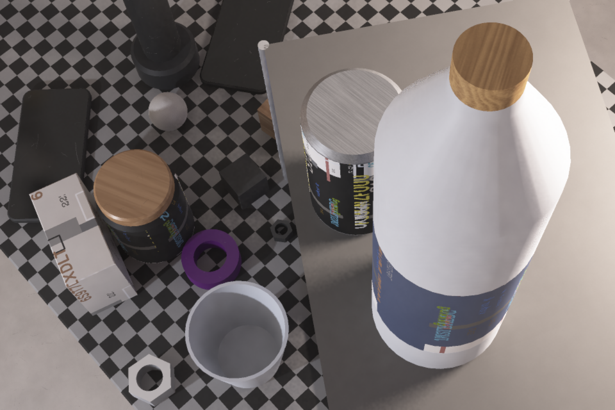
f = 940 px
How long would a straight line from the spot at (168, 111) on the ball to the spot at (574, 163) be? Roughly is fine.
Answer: Measured in 3D, the distance from the spot at (168, 111) on the ball to the spot at (574, 163) is 43 cm.
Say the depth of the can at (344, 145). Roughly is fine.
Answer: Along the camera's viewing axis, the can at (344, 145) is 55 cm out.
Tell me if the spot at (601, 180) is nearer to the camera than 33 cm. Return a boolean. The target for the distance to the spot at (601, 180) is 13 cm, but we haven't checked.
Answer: false
